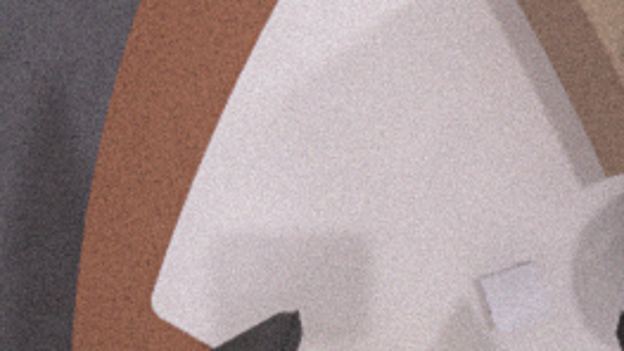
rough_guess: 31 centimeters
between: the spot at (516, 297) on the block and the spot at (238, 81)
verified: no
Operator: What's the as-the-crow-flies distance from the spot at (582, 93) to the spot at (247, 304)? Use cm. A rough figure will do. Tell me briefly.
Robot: About 19 centimeters, straight-line.
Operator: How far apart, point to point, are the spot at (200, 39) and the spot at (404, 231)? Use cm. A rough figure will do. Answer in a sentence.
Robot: My estimate is 15 centimeters.
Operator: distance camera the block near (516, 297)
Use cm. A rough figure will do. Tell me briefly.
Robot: 21 centimeters, roughly.
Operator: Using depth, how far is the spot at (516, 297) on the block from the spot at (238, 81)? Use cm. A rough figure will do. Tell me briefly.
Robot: Close to 17 centimeters.
